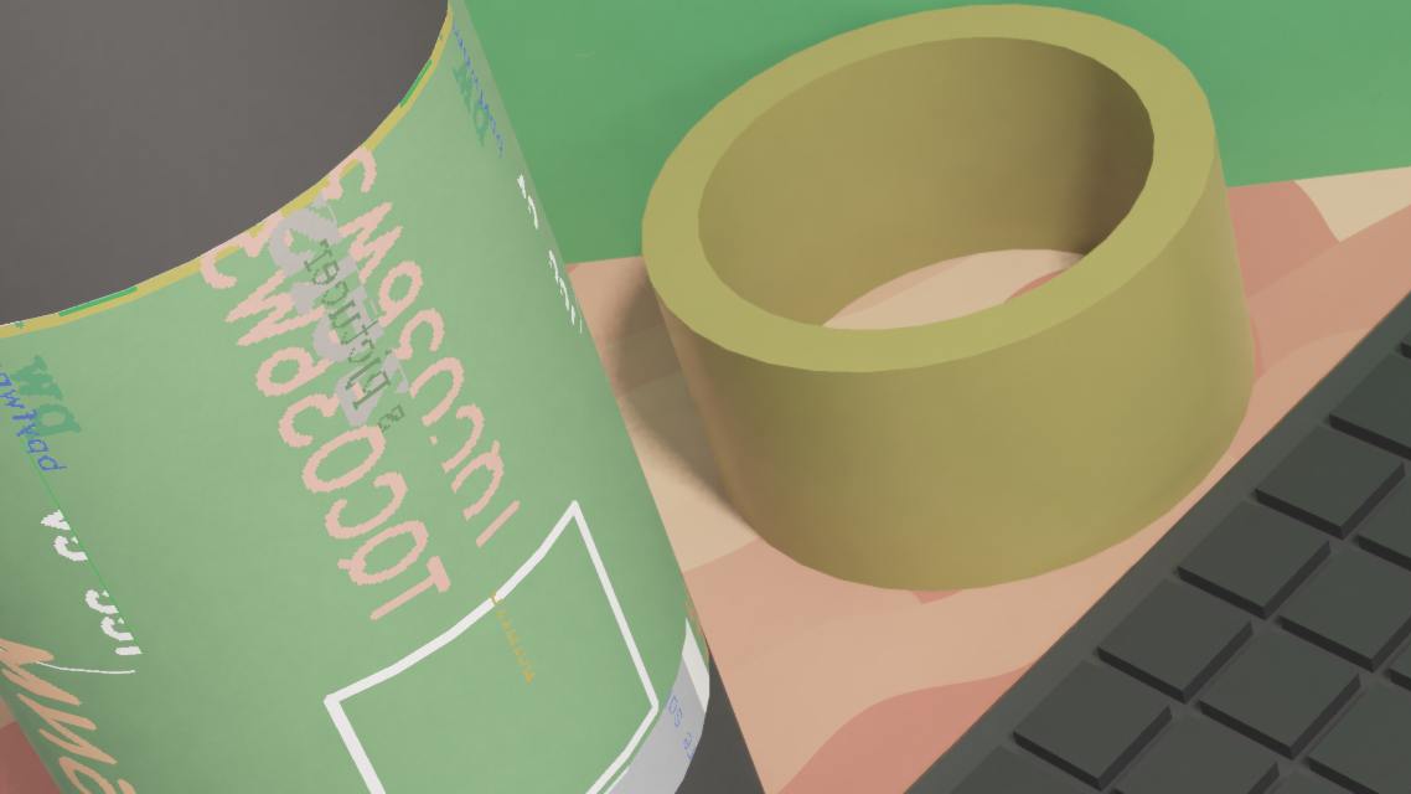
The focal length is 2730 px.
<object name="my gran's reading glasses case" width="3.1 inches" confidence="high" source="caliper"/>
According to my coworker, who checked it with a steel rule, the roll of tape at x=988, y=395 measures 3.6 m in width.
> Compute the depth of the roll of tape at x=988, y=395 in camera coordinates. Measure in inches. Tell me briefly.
About 16.2 inches.
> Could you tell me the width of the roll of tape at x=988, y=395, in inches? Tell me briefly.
3.6 m can't be right. It looks like about 3.6 inches.
